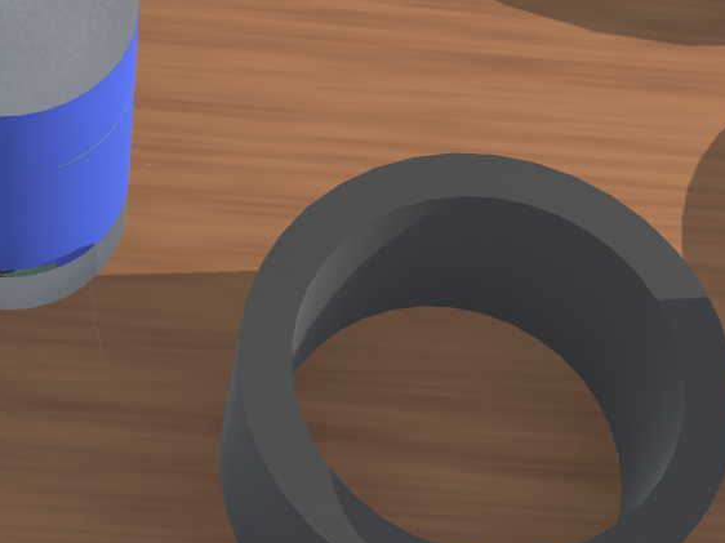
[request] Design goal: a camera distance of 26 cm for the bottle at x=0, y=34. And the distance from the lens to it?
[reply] Around 33.2 cm.
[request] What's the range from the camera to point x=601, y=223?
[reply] Around 38.9 cm.
